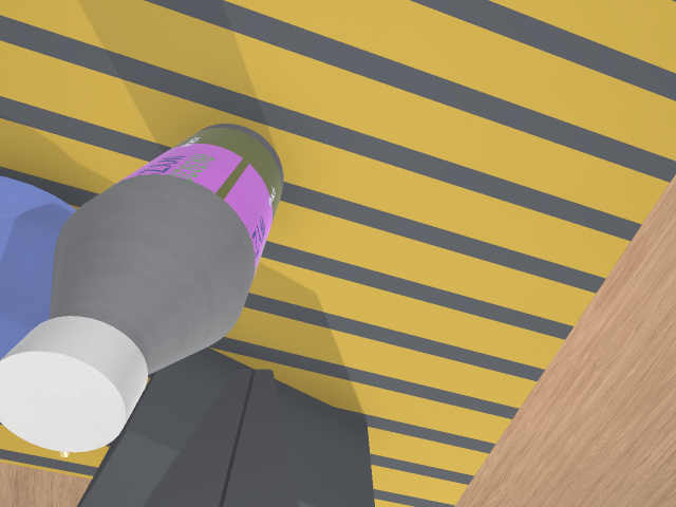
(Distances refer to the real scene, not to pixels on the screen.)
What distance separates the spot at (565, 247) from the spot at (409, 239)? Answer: about 10.6 cm
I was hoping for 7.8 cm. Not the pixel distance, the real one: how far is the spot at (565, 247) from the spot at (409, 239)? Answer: about 10.6 cm
